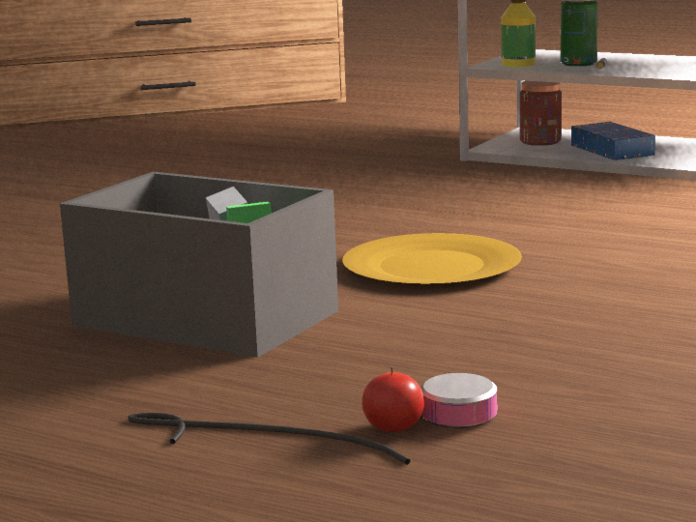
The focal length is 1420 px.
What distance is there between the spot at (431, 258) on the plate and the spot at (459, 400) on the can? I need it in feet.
2.1
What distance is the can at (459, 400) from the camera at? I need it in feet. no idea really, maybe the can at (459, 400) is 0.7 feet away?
5
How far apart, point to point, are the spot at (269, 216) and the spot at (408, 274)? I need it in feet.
1.2
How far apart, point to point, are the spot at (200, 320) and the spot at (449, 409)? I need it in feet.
1.4
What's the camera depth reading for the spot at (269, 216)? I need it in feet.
5.8
